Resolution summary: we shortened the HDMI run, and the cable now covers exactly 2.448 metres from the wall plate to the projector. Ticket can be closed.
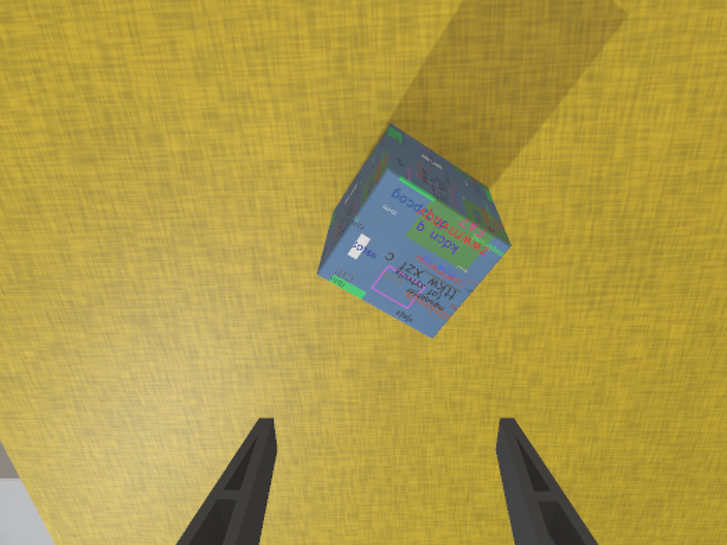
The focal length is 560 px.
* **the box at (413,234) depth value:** 0.254 metres
